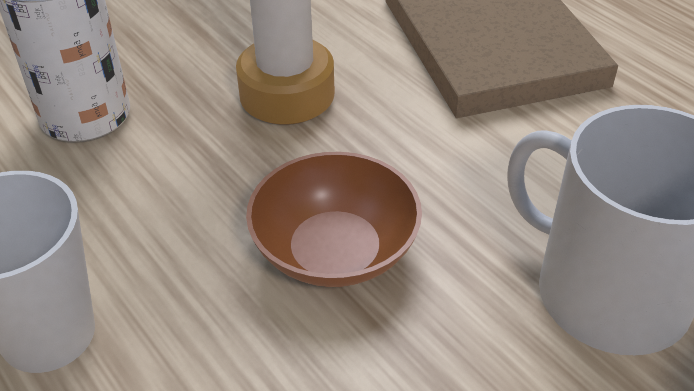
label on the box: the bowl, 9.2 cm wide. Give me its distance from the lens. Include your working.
Physical size = 9.2 cm (your figure)
Edges: (246, 219), (421, 219)
Size in the image = 421 - 246 = 175 px
Focal length: about 850 px
Distance = focal length * physical size / size in the image = 850 * 9.2 / 175 = 44.7 cm
